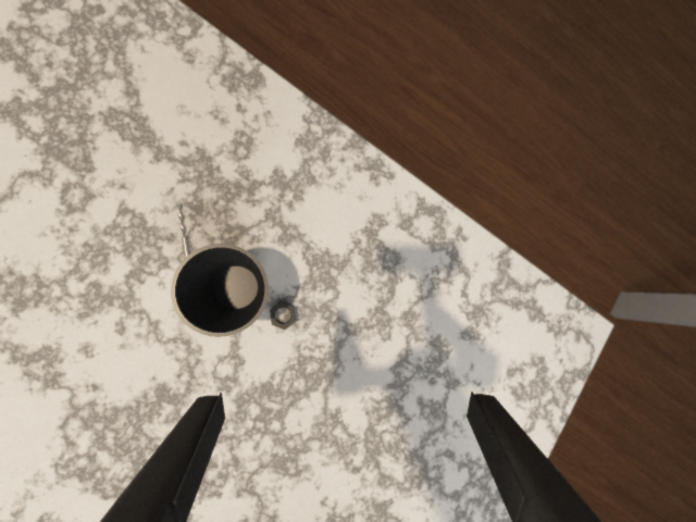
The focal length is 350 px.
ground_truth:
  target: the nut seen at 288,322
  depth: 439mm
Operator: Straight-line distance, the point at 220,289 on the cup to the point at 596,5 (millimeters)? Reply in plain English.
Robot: 2289mm
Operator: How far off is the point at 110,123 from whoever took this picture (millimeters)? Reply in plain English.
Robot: It's 427mm away.
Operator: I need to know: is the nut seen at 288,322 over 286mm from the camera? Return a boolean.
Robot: true
